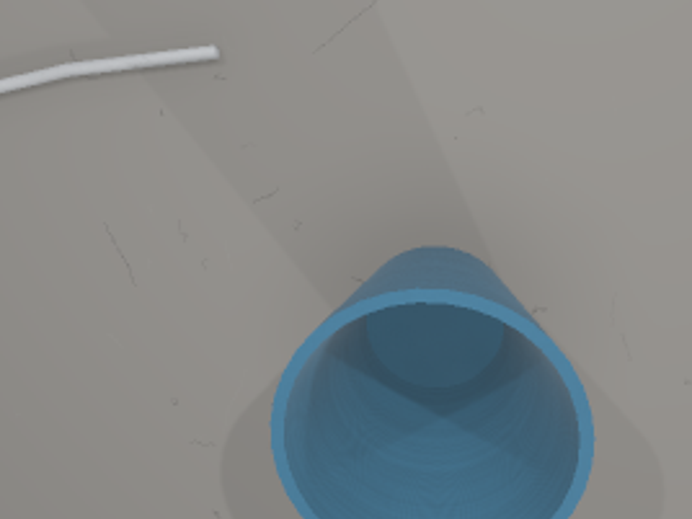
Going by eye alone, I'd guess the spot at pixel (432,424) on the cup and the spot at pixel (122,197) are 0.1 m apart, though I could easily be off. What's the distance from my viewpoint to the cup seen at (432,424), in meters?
0.224 m

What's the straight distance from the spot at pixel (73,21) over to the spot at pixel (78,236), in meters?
0.067 m

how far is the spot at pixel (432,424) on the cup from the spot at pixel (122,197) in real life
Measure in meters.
0.12 m

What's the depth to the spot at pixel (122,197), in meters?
0.245 m

